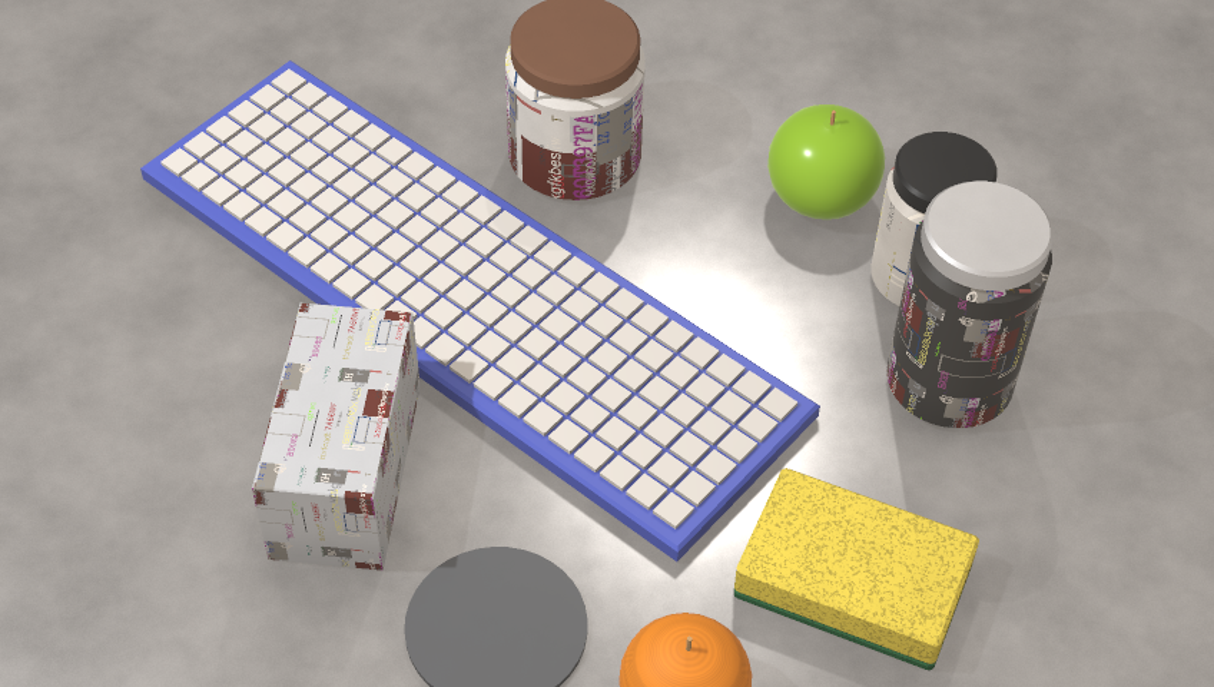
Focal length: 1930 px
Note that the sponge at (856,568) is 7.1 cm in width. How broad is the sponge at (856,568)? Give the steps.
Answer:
Real size ≈ 7.1 cm (as stated)
So the width is 7.1 cm.
